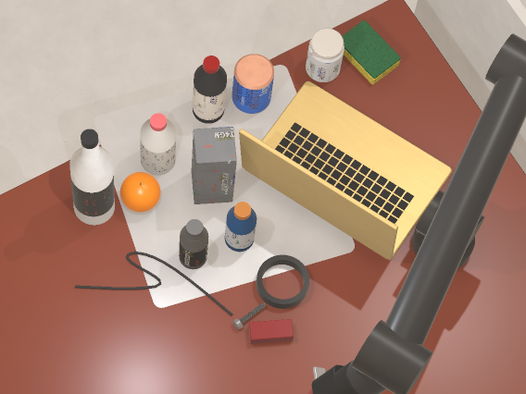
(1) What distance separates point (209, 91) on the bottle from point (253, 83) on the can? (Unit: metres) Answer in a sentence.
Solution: I get 0.09 m.
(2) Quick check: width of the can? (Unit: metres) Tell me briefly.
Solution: 0.07 m wide.
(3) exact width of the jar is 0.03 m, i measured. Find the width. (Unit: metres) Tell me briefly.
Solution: 0.03 m
